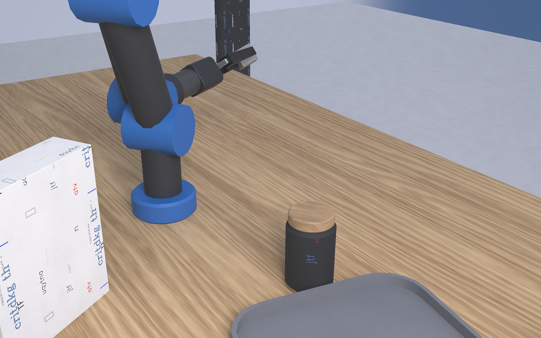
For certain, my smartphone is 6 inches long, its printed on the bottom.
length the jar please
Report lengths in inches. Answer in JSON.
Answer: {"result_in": 4.3}
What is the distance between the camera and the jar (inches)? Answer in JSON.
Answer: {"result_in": 29.4}
